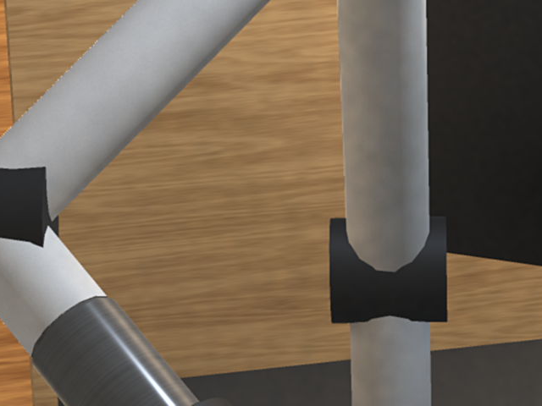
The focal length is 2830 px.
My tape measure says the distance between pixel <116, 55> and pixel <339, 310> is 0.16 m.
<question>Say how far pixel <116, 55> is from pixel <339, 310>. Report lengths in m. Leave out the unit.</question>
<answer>0.16</answer>
